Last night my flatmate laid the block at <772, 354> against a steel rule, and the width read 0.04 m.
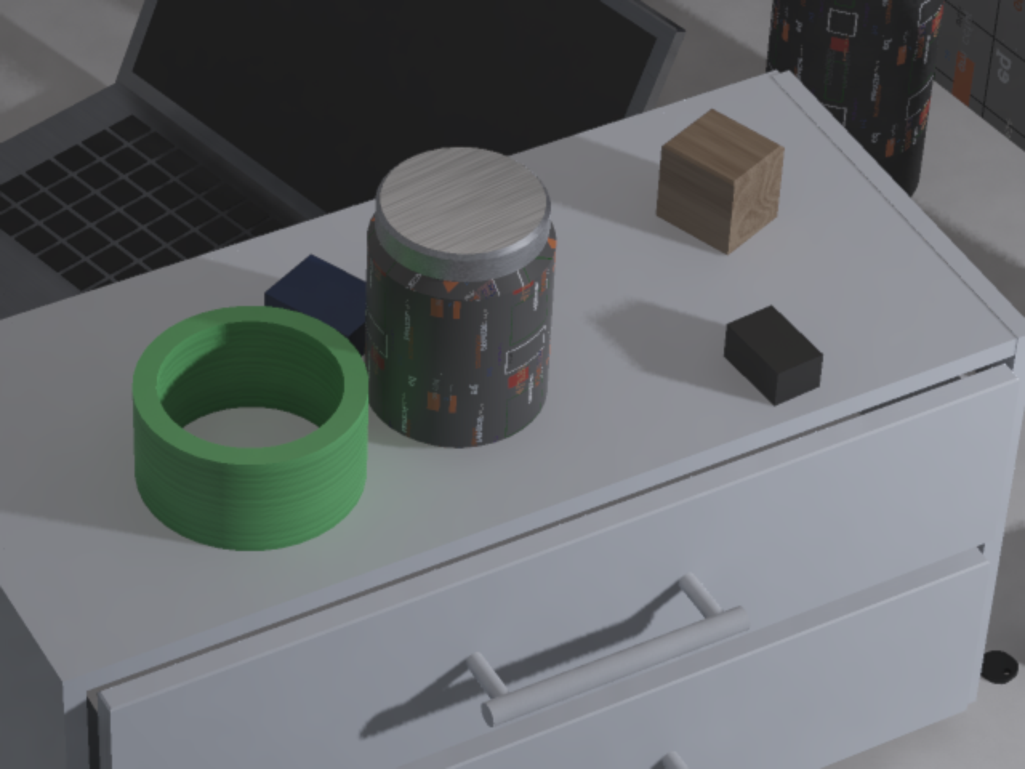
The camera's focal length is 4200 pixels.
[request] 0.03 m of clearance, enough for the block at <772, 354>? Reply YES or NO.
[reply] NO
